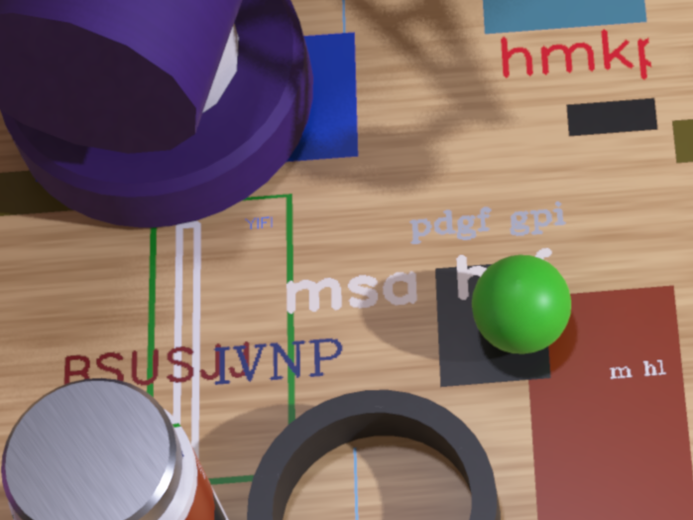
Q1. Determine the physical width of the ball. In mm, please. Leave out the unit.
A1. 39

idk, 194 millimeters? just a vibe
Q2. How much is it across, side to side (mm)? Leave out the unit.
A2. 39

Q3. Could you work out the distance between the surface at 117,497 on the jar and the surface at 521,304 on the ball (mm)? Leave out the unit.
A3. 192

